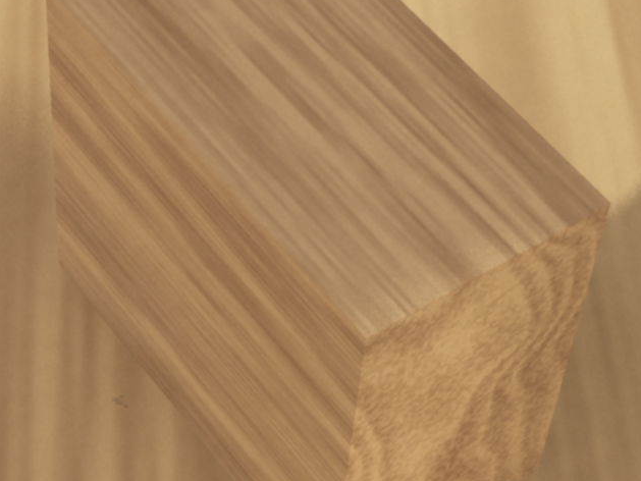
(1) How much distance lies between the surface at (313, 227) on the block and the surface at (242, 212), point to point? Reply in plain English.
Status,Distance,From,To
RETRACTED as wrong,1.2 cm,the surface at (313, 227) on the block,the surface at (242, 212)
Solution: Around 1 cm.
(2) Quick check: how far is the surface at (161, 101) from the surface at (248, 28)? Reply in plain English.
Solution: It's about 1.8 cm.
